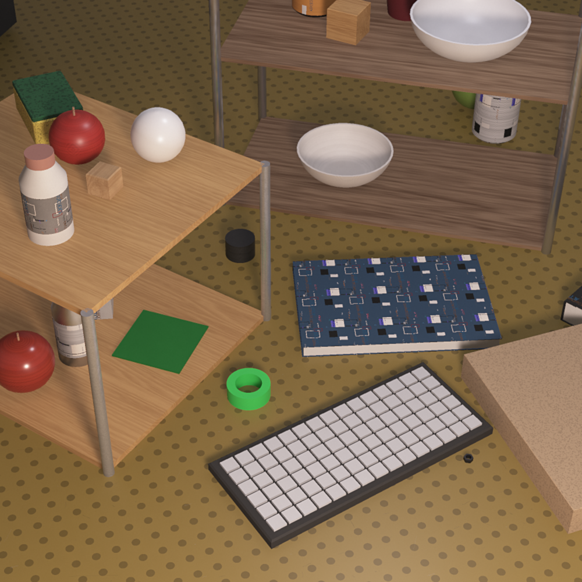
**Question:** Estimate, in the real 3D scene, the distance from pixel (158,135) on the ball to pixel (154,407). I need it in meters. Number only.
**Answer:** 0.3

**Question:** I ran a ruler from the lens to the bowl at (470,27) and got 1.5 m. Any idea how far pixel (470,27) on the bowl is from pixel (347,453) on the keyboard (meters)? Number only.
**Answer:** 0.6

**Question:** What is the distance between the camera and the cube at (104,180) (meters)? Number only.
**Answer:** 1.2

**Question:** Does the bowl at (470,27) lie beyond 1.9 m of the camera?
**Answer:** No.

